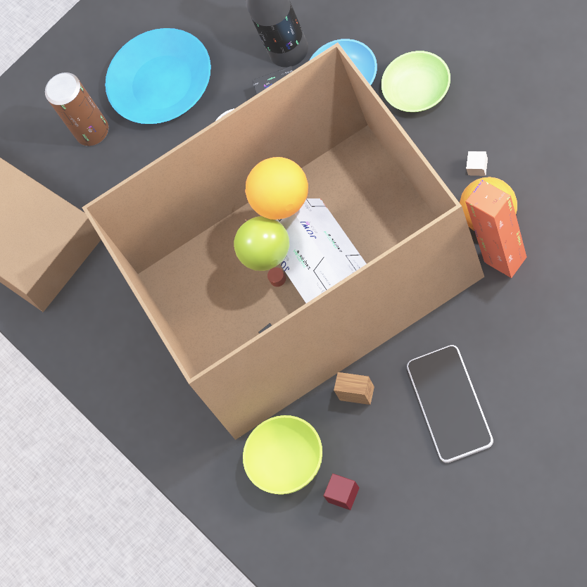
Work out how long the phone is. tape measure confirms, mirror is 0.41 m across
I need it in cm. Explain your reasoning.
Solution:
Depth ≈ 217.9 cm
Opposite edges: (430, 353), (468, 454)
Size in pixels = √((468 − 430)² + (454 − 353)²) = 108 px
Focal length ≈ 1670 px
Physical size = depth × size in pixels / focal length = 217.9 × 108 / 1670 = 14.1 cm
